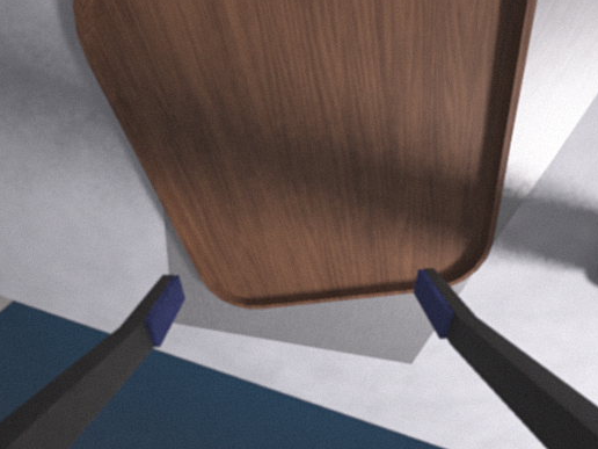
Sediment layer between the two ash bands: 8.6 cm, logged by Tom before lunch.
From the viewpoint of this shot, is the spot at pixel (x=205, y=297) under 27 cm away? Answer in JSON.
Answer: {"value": false}
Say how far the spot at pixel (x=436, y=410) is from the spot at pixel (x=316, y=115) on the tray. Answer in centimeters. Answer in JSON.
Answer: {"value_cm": 46.5}
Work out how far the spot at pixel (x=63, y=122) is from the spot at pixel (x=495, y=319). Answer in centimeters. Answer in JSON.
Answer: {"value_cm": 46.6}
